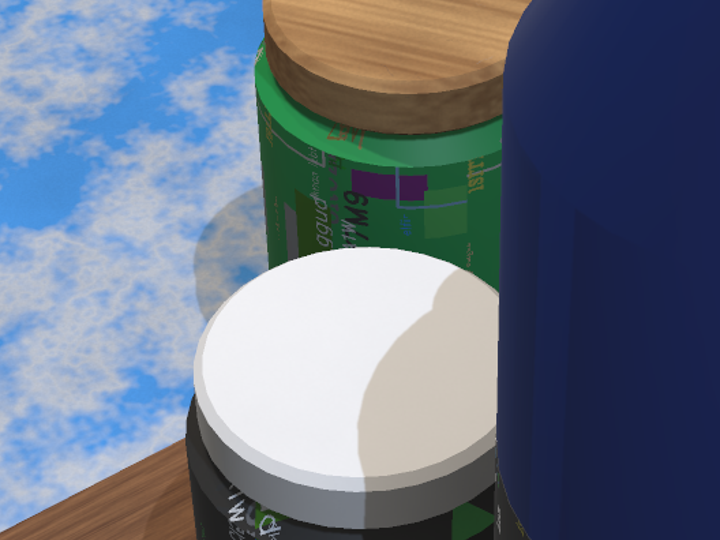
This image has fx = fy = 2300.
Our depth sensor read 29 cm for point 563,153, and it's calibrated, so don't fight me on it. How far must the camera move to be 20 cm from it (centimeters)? 9 cm
